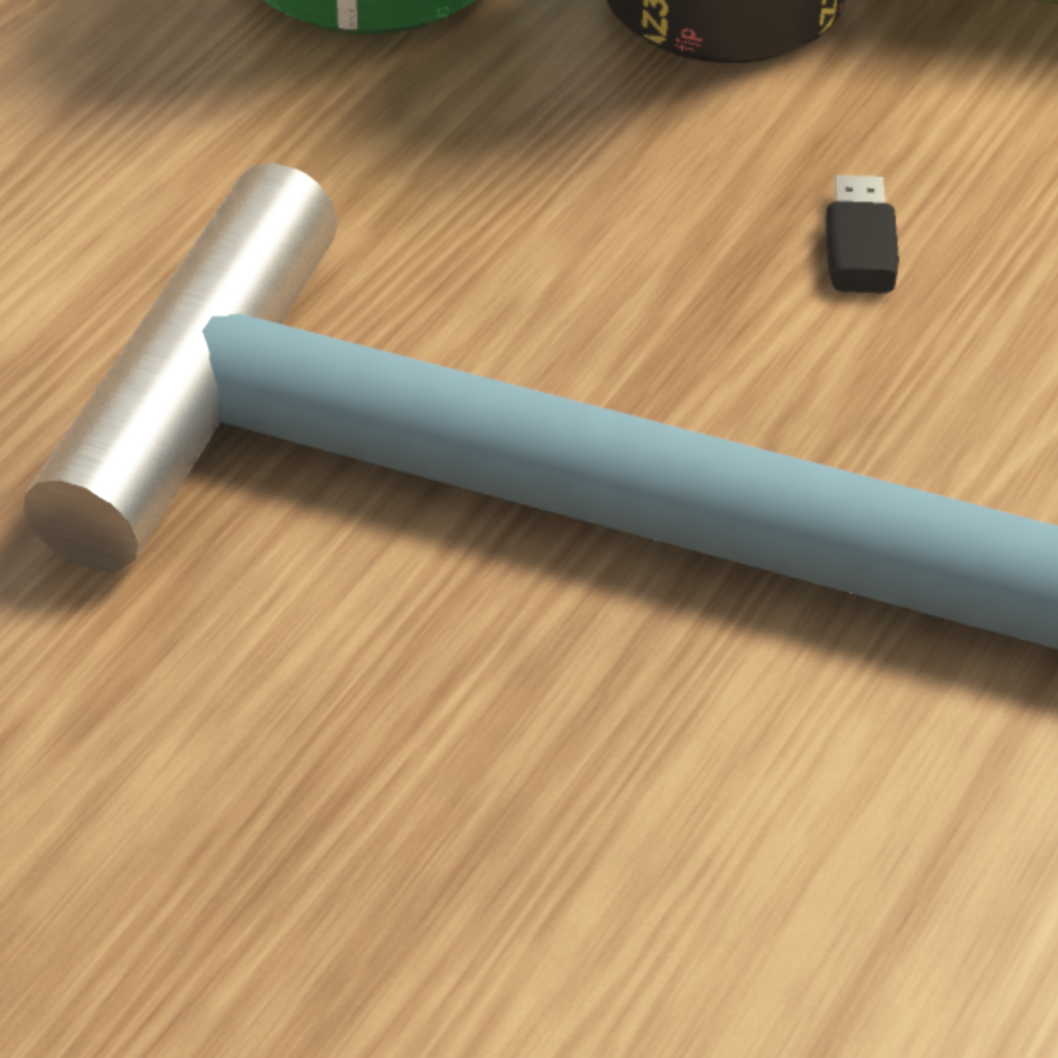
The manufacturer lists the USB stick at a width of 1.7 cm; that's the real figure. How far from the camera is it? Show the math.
True span = 1.7 cm (from the question)
Edge pixels: (828, 235), (897, 232)
Span in the image = sqrt((897 - 828)^2 + (235 - 232)^2) = 69 px
Focal length ≈ 2440 px
Distance = focal length * true span / span in the image = 2440 * 1.7 / 69 = 60.1 cm
